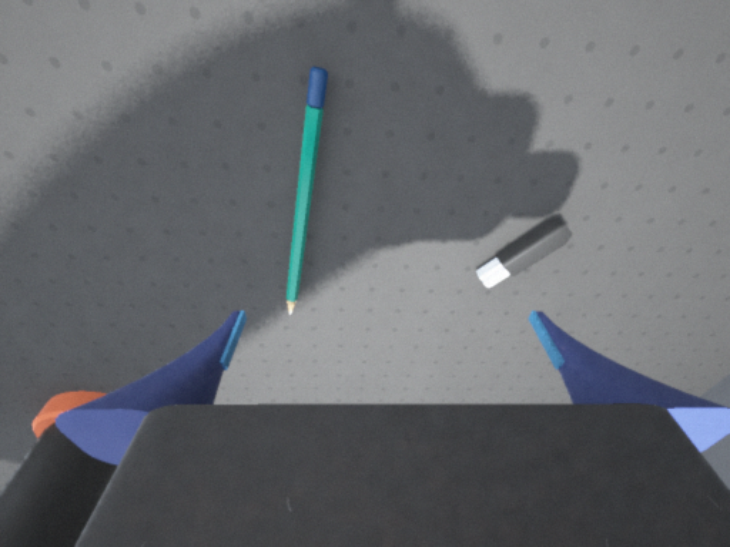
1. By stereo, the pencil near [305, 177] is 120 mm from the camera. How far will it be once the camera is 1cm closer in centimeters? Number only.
11
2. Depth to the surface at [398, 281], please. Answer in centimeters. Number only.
16.1
